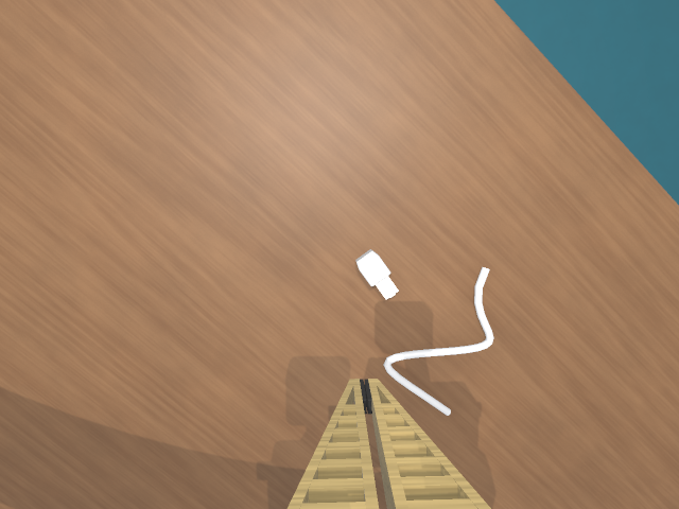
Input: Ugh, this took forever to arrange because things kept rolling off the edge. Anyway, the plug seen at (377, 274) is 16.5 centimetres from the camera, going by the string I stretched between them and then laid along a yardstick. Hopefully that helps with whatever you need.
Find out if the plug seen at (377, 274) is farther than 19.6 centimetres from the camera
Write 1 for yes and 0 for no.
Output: 0
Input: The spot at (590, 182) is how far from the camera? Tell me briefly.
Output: The spot at (590, 182) sits 16.9 centimetres from the camera.
